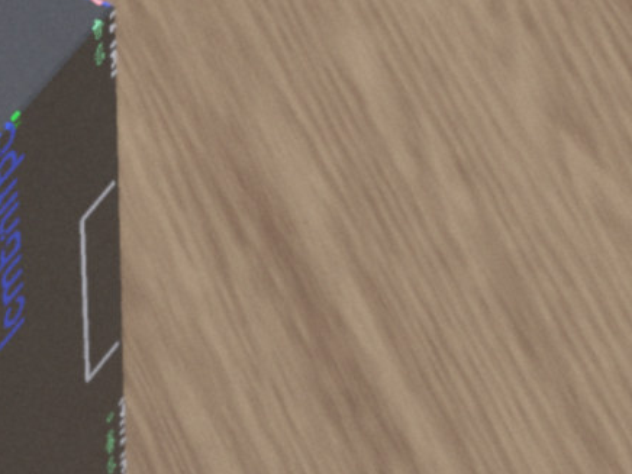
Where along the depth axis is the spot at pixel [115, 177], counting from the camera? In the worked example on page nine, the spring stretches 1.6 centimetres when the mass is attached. 94.7 centimetres from the camera.
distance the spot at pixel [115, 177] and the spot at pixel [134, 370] 111.7 centimetres or so.
